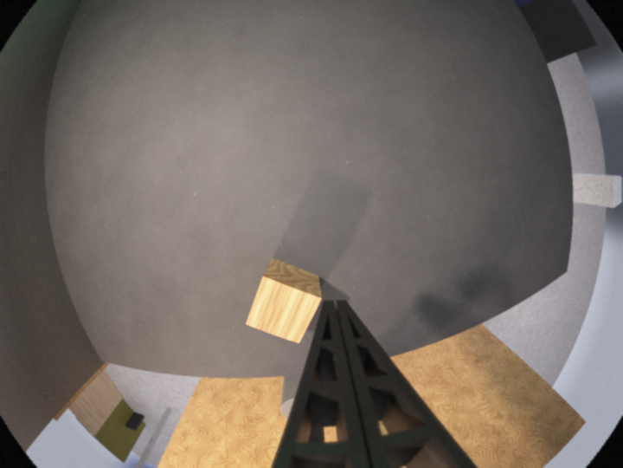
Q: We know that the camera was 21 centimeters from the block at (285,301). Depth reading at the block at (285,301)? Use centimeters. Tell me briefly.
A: The camera is 21 cm from the block at (285,301).
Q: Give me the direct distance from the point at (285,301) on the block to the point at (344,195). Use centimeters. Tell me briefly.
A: Straight line: 13.3 cm.
